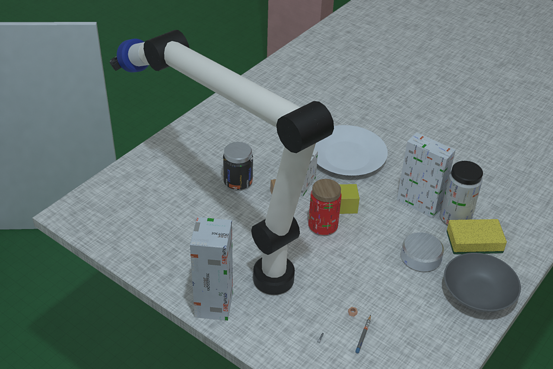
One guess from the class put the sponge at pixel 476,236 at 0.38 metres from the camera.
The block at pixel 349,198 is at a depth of 1.69 metres.
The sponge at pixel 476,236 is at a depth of 1.63 metres.
